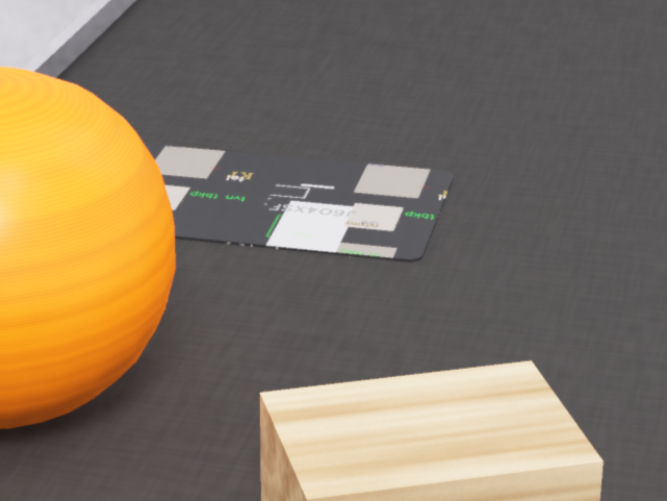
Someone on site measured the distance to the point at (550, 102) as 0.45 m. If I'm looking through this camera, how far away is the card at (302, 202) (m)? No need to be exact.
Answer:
0.4
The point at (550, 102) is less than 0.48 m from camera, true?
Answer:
yes
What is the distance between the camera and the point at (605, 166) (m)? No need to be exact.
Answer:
0.42
